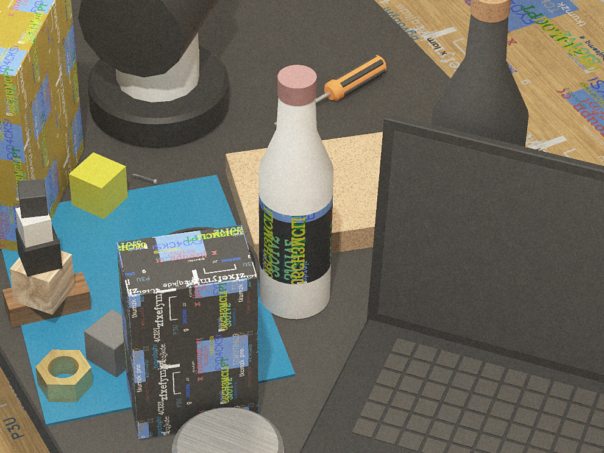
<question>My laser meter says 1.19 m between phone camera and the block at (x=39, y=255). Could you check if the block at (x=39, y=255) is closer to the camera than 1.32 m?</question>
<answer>Yes</answer>
